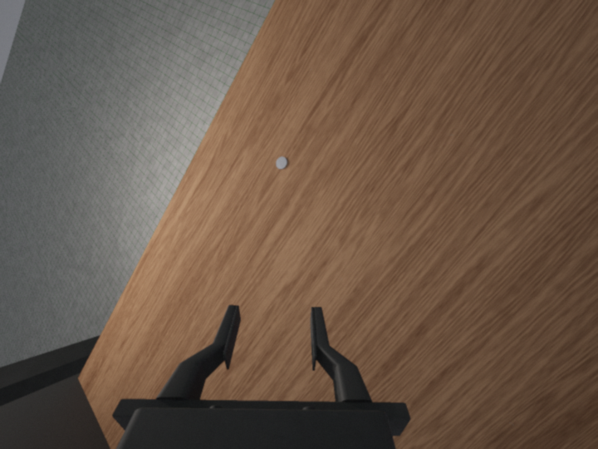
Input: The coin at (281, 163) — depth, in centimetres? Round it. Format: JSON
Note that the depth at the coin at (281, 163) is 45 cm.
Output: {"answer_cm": 45}
